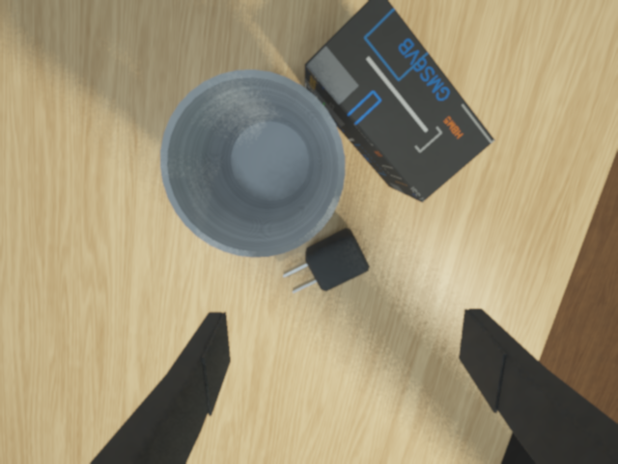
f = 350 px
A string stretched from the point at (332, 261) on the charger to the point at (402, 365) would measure 0.11 meters.
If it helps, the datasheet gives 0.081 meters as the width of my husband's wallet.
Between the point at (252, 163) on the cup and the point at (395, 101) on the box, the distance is 0.102 meters.
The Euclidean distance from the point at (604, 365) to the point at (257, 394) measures 1.416 meters.
